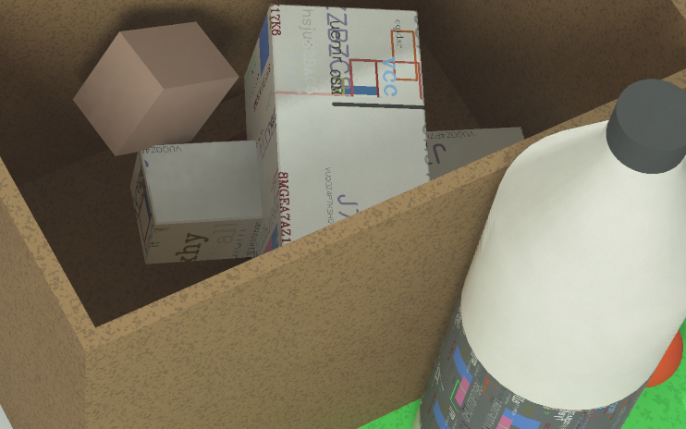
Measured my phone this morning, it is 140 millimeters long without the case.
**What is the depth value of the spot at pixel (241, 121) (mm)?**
Roughly 1073 millimeters.

